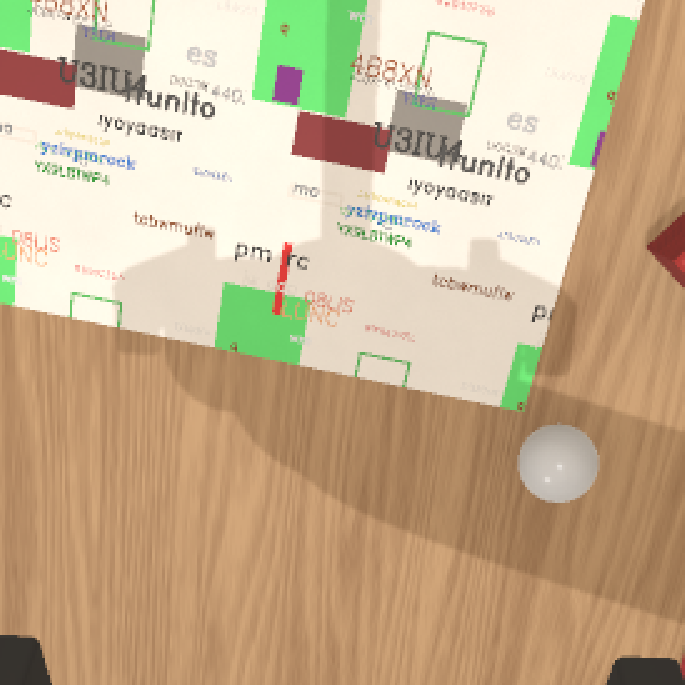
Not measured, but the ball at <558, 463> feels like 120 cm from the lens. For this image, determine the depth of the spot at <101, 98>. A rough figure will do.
29 cm
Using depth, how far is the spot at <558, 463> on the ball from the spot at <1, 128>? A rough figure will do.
21 cm
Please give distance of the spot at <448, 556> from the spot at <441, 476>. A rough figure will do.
3 cm
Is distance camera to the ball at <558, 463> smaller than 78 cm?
yes
